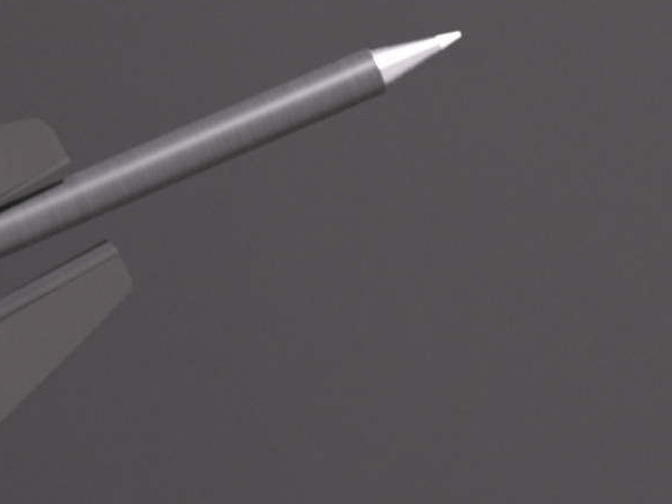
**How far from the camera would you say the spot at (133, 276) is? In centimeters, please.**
161.4 centimeters, roughly.

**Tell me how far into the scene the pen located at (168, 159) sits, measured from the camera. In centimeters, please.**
Roughly 67 centimeters.

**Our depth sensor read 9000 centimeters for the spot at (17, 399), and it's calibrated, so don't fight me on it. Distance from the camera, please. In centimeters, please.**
I think there's been a mix-up: it looks like 67.1 centimeters, not 9000 centimeters.

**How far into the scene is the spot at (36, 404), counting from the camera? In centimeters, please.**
It's 160.3 centimeters away.

